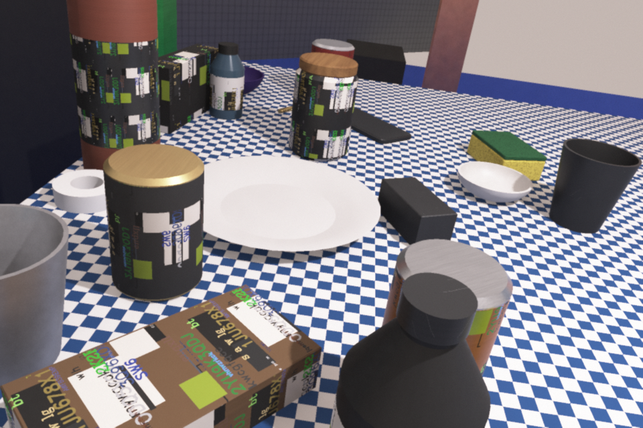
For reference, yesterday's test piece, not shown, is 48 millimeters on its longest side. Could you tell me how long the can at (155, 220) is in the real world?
~126 millimeters
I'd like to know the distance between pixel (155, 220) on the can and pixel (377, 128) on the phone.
~532 millimeters
